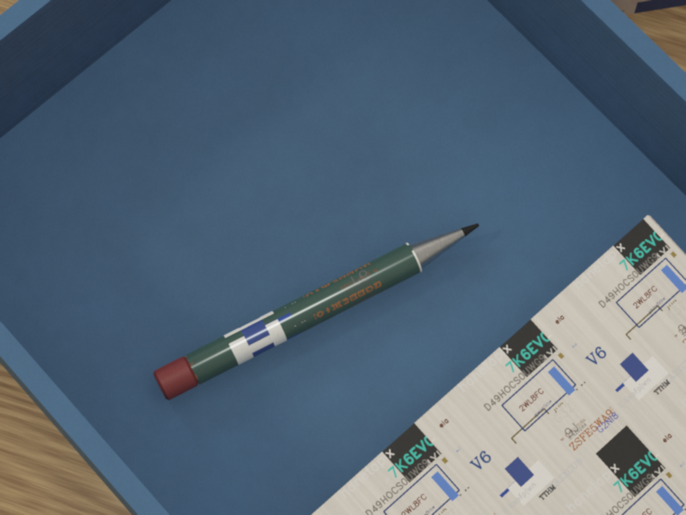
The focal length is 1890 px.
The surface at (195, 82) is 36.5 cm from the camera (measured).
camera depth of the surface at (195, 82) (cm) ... 36.5
